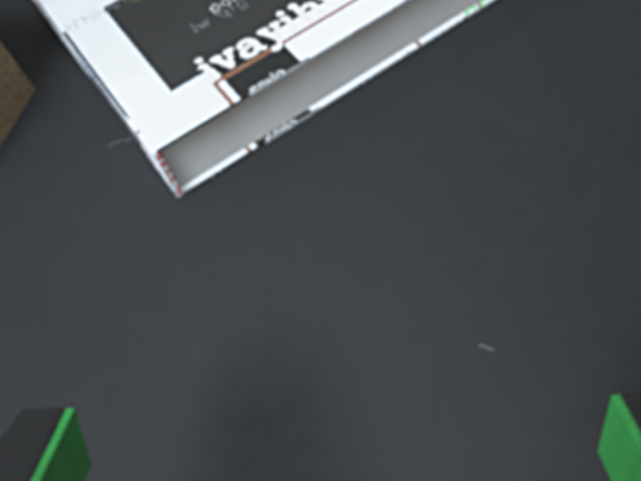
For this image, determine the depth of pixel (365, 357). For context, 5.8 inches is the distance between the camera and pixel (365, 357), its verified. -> 5.8 inches
